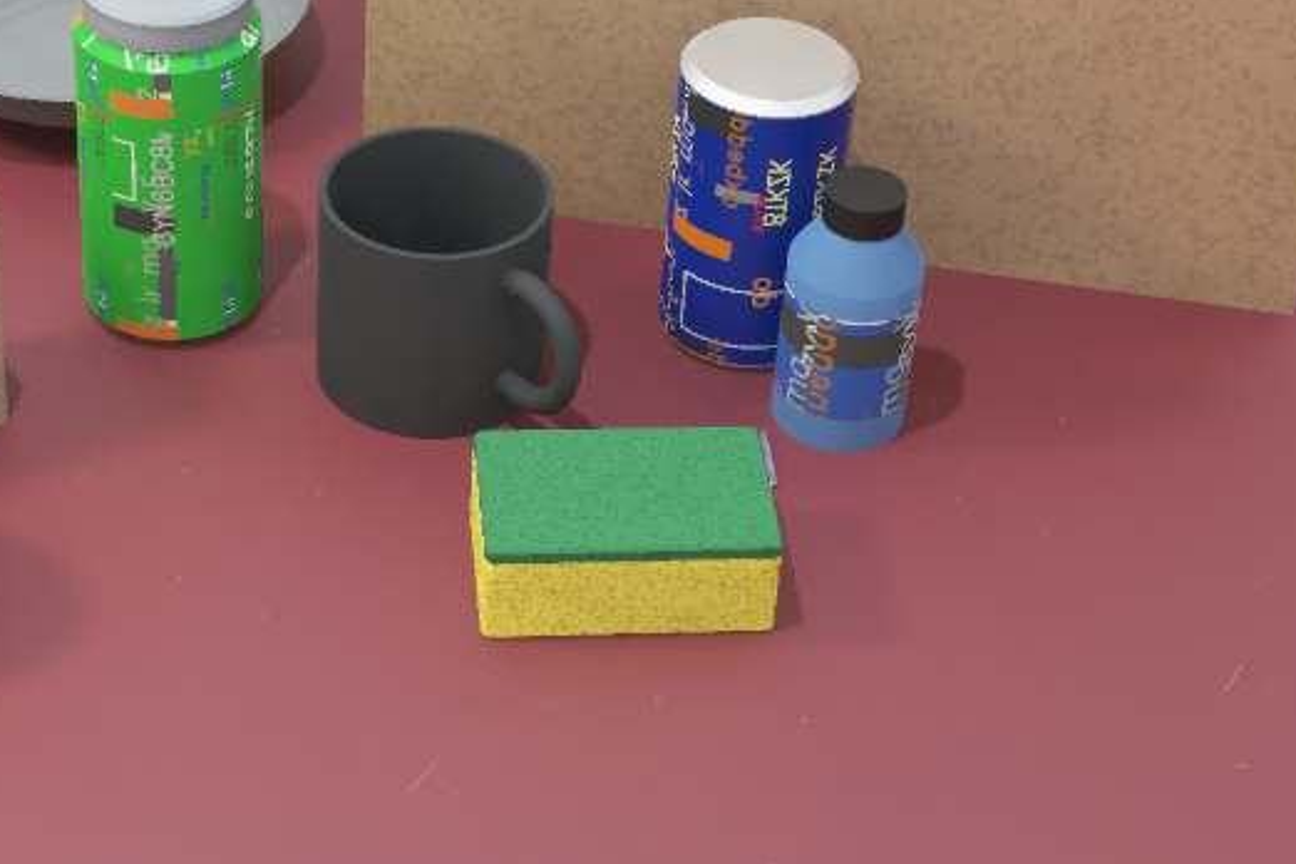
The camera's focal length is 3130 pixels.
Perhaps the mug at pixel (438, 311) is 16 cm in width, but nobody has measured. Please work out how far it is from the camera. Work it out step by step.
Actual span ≈ 8.6 cm
Opposite edges: (319, 283), (547, 283)
Span in the image = 547 - 319 = 228 px
Depth = focal length × actual span / span in the image = 3130 × 8.6 / 228 = 118.1 cm
